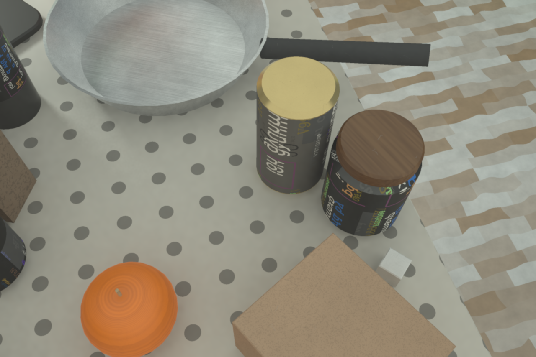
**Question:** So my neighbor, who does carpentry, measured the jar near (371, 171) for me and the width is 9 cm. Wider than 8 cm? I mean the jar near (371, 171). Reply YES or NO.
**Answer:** YES.

